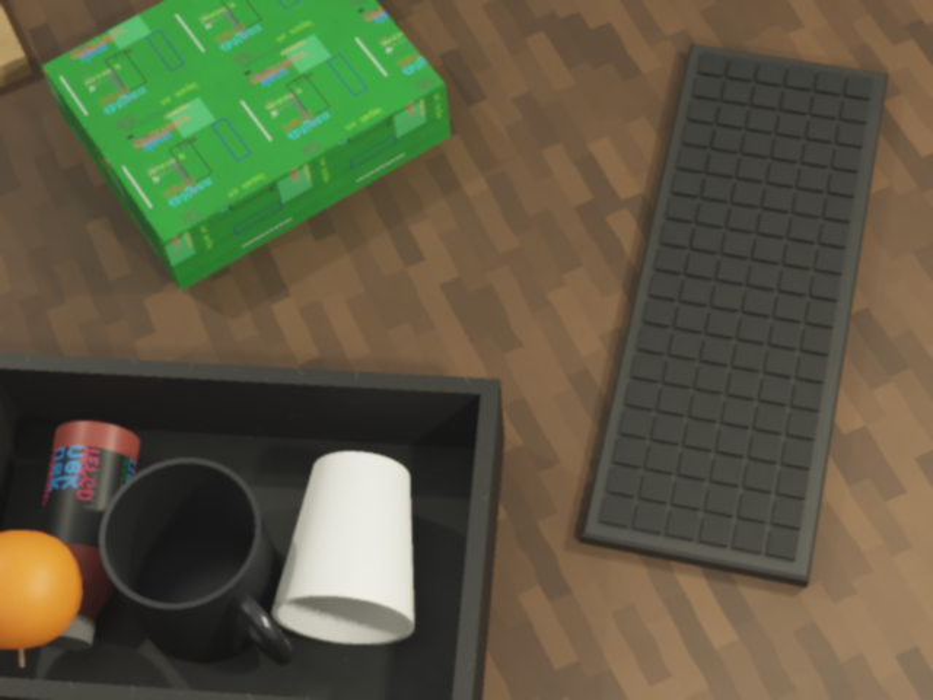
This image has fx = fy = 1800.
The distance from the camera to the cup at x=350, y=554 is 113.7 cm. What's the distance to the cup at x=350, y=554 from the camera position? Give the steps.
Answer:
Distance = 113.7 cm (given)
Answer: 113.7 cm
